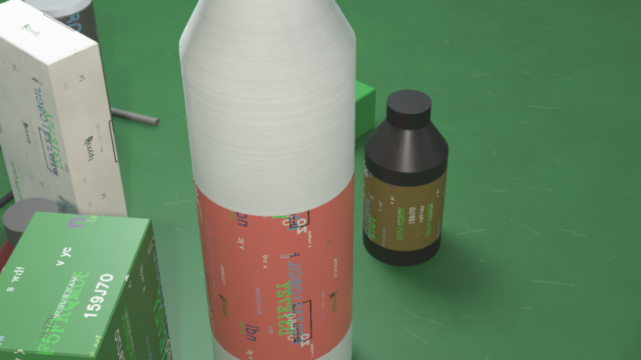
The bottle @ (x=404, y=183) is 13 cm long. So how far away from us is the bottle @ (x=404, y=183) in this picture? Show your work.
Physical size = 13.0 cm (as stated)
Opposite edges: (398, 266), (410, 89)
Size in pixels = sqrt((410 - 398)**2 + (266 - 89)**2) = 177 px
Focal length ~ 940 px
Distance = focal length * physical size / size in pixels = 940 * 13.0 / 177 = 69.0 cm
